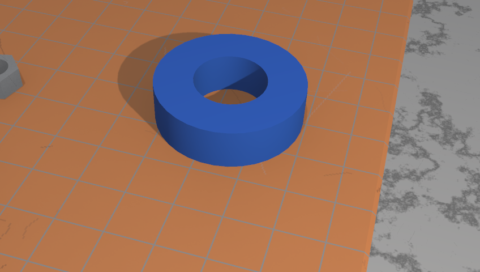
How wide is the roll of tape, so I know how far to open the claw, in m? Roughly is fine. ~0.06 m
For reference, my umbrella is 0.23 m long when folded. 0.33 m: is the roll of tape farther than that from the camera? no
